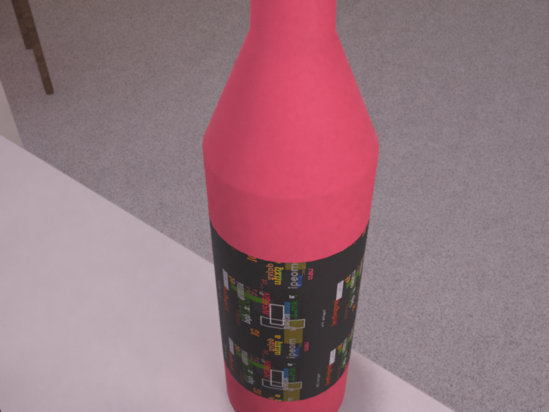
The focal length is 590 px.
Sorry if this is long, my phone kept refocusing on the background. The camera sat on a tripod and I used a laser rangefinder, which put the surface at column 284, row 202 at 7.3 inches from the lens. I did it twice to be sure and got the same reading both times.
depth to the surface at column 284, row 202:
7.3 inches
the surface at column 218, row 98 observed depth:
64.3 inches
